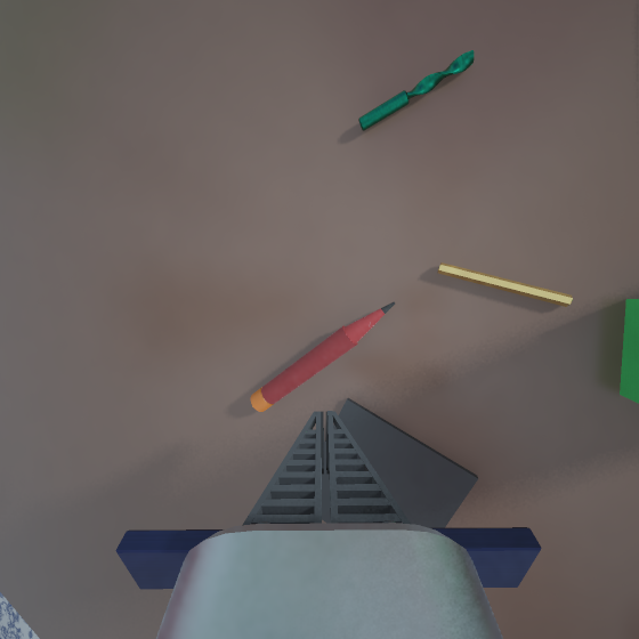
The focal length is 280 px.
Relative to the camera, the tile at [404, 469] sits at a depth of 7.9 inches.
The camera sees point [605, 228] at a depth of 6.2 inches.
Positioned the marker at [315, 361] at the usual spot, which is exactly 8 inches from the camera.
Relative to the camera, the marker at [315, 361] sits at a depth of 8 inches.
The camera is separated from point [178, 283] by 10.2 inches.
